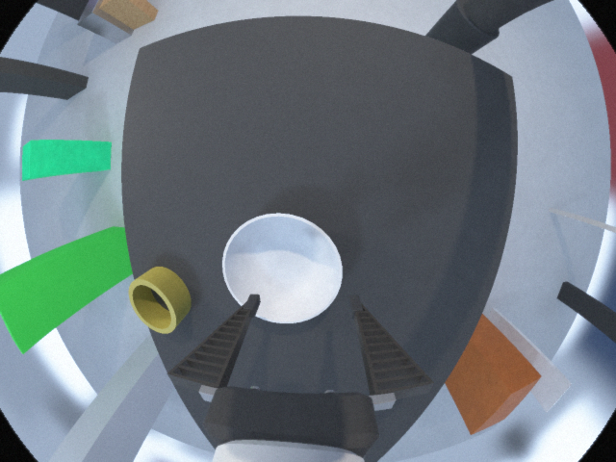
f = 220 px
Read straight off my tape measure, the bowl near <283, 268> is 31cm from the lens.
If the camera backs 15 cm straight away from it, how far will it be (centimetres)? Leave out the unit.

46

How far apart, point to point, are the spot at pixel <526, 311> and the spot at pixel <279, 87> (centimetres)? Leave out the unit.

302.5

